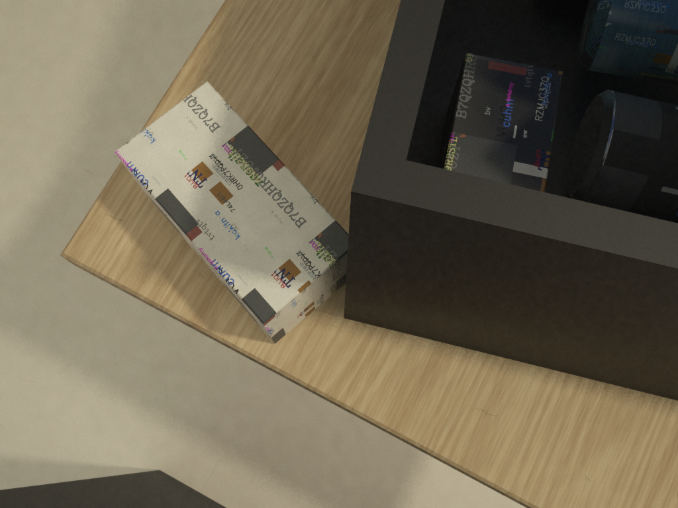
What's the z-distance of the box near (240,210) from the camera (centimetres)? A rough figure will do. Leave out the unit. 37
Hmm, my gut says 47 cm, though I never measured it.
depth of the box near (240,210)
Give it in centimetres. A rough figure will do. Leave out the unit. 37
